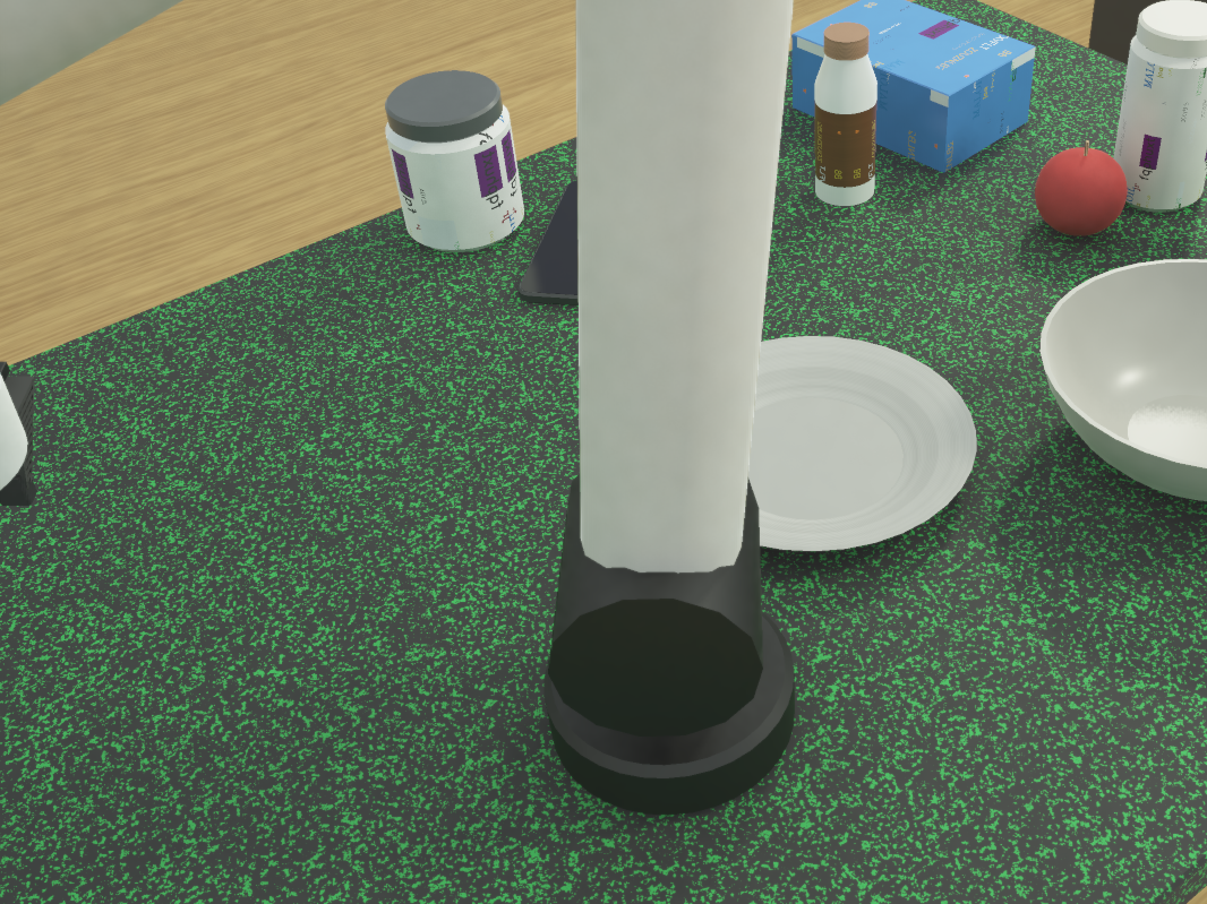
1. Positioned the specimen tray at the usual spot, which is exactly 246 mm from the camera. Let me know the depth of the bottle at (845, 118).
Around 971 mm.
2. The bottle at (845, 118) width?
Just about 40 mm.
